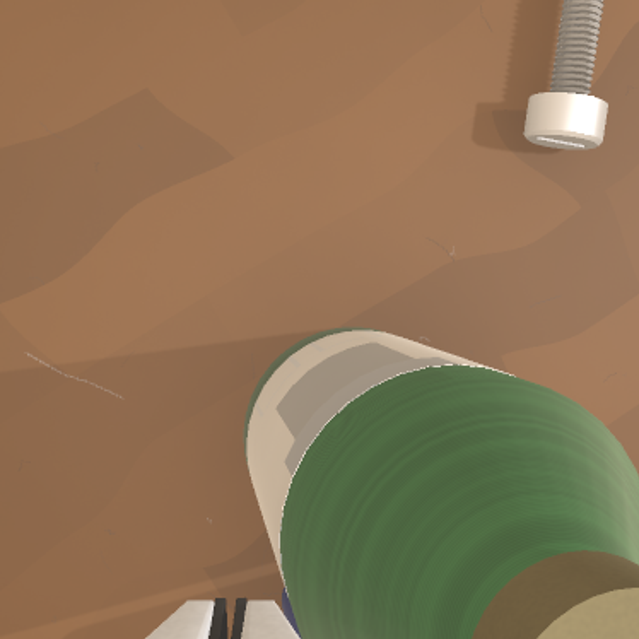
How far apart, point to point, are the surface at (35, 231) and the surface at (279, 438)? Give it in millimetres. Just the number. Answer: 104
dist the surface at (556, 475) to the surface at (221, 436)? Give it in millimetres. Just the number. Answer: 145
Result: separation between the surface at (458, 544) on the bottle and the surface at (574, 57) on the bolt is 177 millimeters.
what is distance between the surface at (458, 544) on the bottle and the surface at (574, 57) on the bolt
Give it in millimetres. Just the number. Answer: 177
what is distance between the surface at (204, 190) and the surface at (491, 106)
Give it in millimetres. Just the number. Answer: 90
